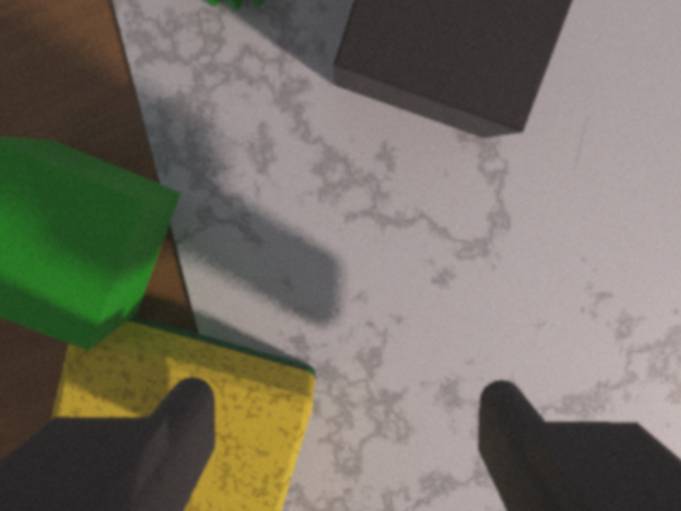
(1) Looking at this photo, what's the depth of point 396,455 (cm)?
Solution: 21.1 centimeters
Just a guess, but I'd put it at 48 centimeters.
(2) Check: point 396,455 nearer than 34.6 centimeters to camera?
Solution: yes
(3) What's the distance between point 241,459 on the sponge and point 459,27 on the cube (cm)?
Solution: 12.1 centimeters
